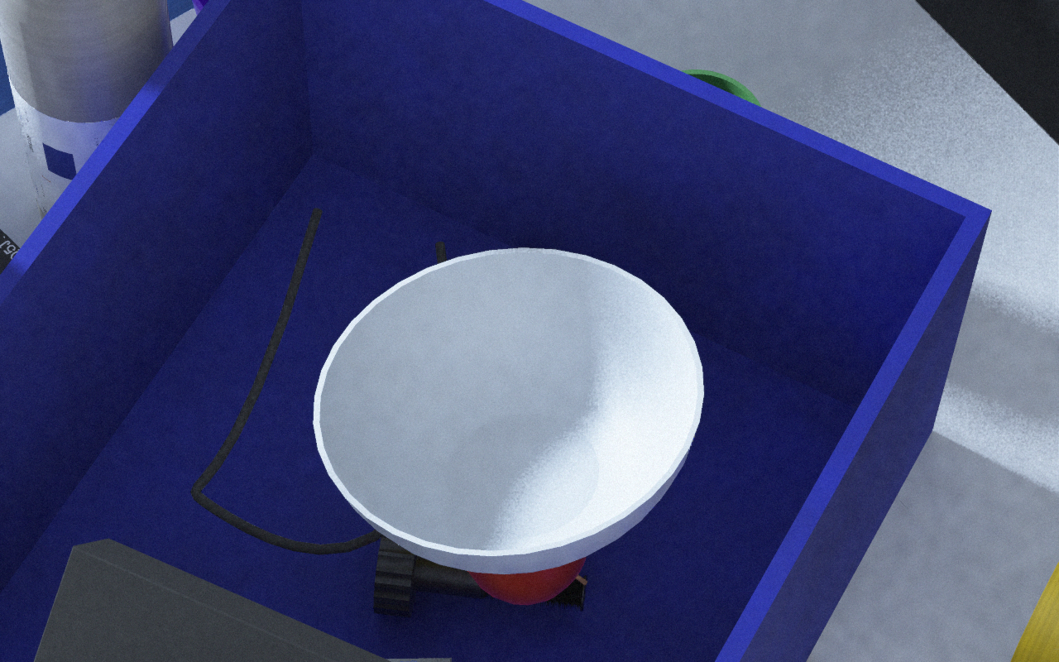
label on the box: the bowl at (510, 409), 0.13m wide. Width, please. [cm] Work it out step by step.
Real size ≈ 13.0 cm (from the question)
So the width is 13.0 cm.
